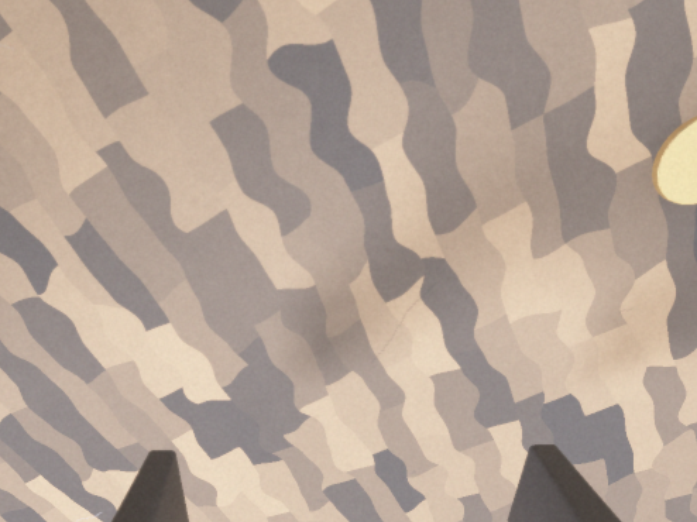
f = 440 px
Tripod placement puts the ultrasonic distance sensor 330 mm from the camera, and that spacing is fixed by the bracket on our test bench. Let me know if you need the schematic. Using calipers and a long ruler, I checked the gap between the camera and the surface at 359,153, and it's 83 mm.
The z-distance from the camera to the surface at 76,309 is 88 mm.
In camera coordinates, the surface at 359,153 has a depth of 83 mm.
